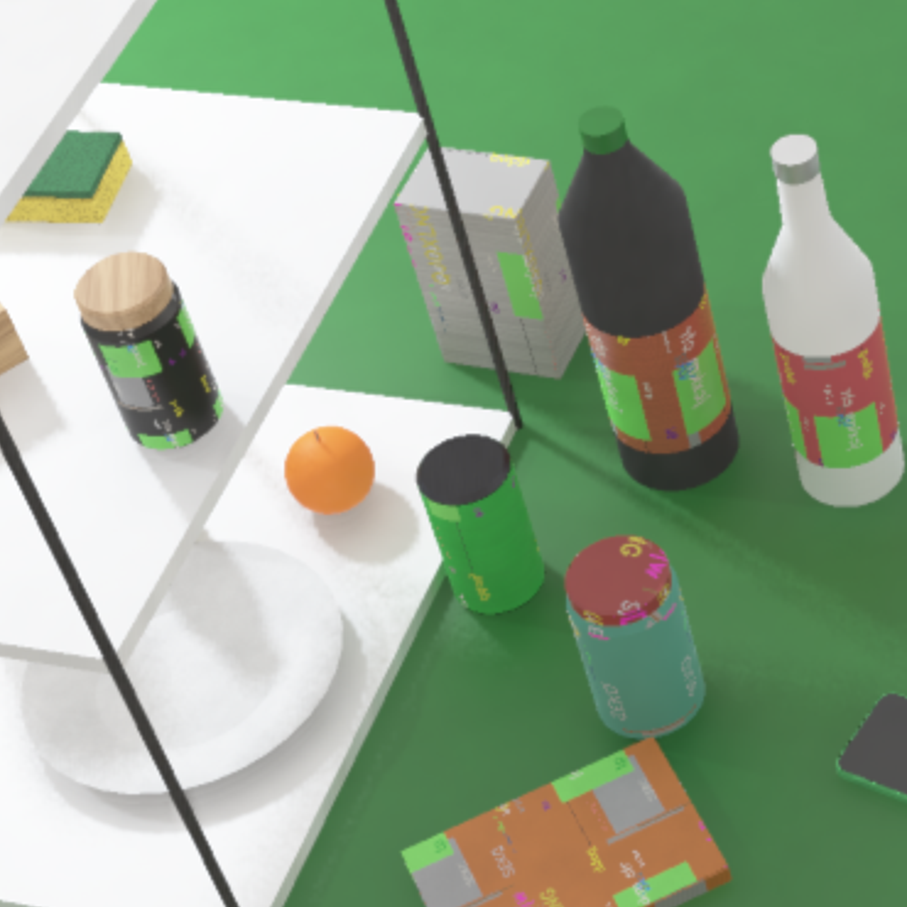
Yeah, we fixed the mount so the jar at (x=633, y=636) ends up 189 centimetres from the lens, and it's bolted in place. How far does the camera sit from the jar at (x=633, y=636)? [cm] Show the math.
Depth ~ 189.0 cm (given)
So the depth is 189.0 cm.
